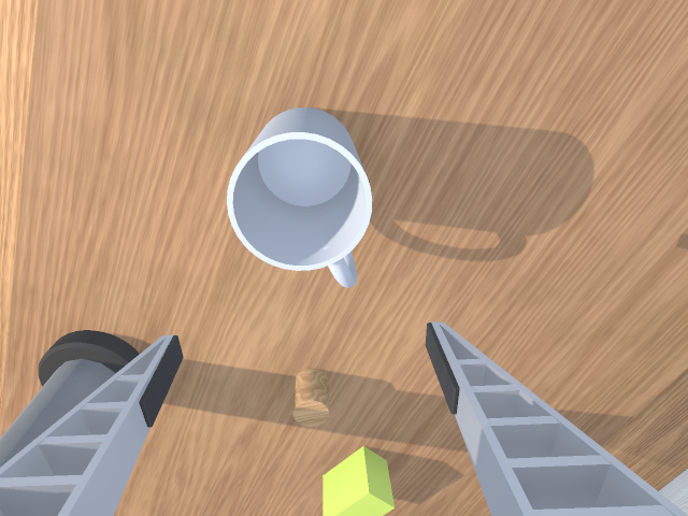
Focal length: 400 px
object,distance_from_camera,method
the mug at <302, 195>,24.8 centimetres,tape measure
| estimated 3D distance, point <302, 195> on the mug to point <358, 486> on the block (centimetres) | 24.5 |
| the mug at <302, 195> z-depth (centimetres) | 24.8 |
